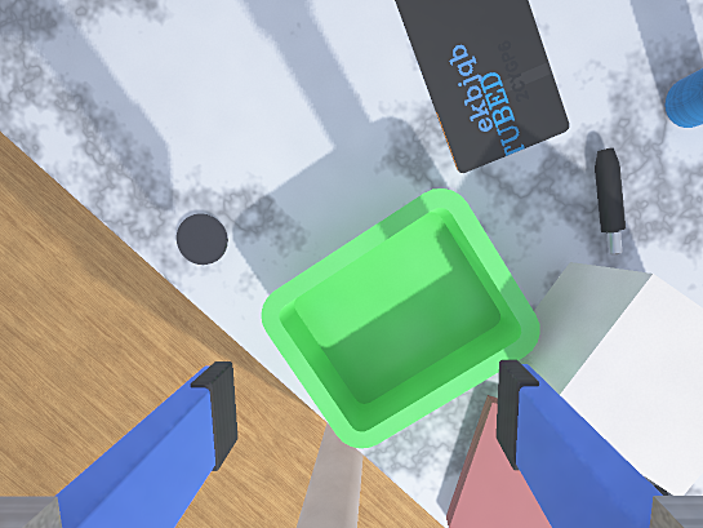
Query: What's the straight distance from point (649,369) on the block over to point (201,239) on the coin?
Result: 19 cm.
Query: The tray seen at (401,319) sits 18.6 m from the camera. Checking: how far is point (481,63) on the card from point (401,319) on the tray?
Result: 12.1 cm.
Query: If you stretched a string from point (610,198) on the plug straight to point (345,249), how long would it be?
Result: 12 cm.
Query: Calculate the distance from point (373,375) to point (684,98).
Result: 18.1 cm.
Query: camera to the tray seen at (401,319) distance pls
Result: That 18.6 m doesn't fit this picture. I'd estimate 18.6 cm.
